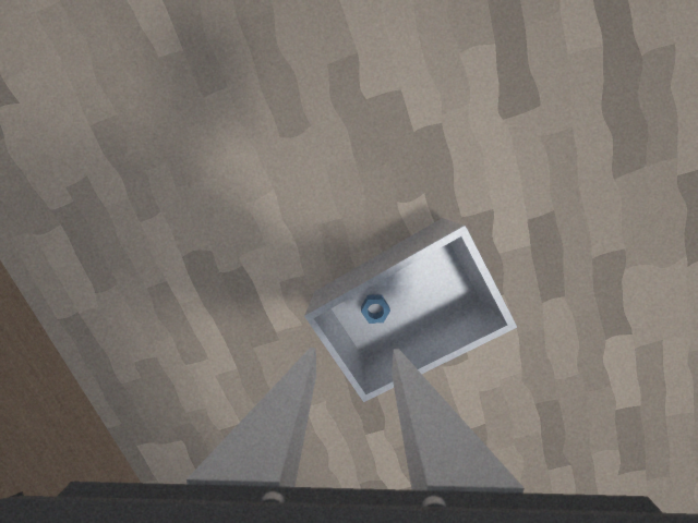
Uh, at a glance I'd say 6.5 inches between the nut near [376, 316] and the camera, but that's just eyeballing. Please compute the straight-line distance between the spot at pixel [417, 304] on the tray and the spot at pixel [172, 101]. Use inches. 7.4 inches
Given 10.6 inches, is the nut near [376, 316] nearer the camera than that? yes
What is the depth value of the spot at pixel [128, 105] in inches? 6.5 inches
